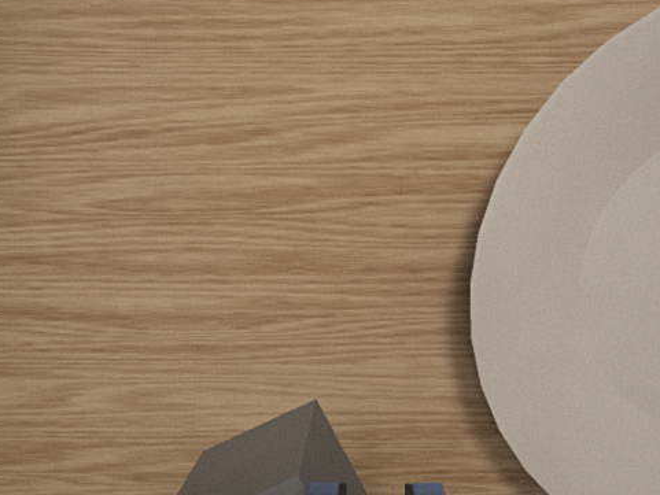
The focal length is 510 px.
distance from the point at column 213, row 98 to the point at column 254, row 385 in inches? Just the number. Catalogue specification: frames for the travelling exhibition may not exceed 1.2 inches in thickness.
5
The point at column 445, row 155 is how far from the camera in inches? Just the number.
8.3
